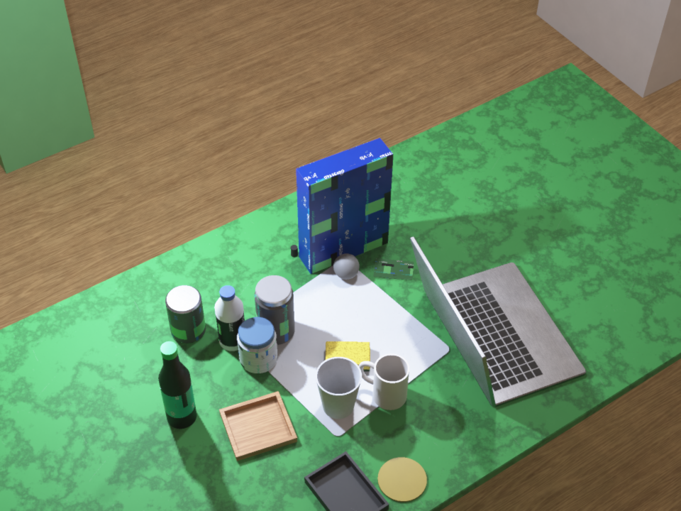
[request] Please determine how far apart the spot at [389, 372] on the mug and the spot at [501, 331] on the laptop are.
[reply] approximately 0.27 meters
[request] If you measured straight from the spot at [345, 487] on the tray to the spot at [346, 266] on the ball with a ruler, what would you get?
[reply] approximately 0.51 meters
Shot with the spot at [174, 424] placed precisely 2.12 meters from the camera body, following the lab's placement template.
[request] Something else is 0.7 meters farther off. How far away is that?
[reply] 2.82 meters
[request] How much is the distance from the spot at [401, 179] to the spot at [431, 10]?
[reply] approximately 1.86 meters
